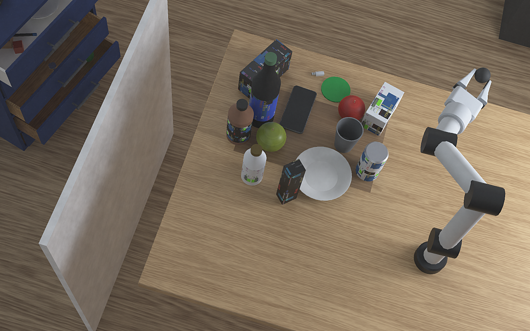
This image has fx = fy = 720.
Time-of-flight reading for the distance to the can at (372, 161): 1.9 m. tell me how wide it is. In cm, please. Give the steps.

Depth = 190.0 cm, as given
Edges: (361, 156), (382, 167)
Apparent span = sqrt((382 - 361)**2 + (167 - 156)**2) = 24 px
Actual span = depth * apparent span / focal length = 190.0 * 24 / 720 = 6.3 cm
